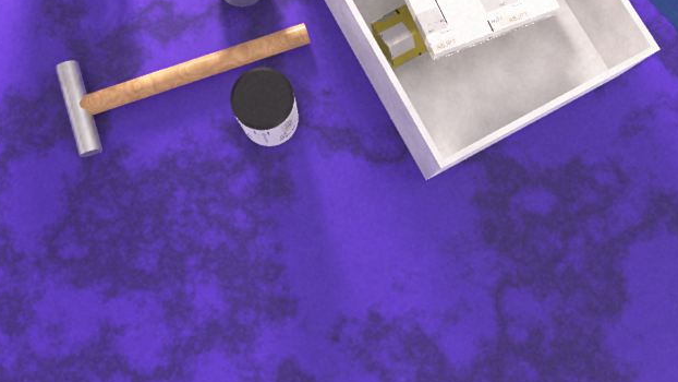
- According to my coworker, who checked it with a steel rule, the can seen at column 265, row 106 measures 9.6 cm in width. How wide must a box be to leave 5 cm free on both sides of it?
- 19.6 cm
